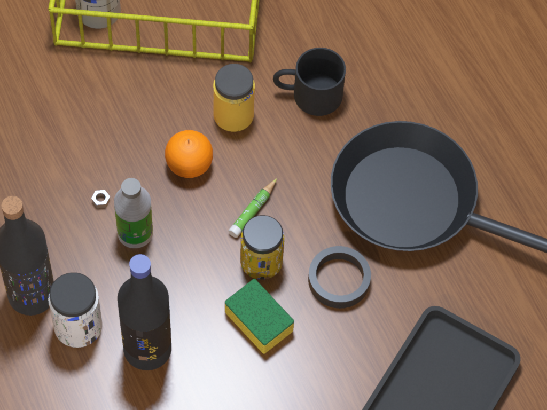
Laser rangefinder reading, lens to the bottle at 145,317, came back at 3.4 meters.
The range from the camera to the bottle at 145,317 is 3.4 meters.
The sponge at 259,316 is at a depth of 3.64 meters.
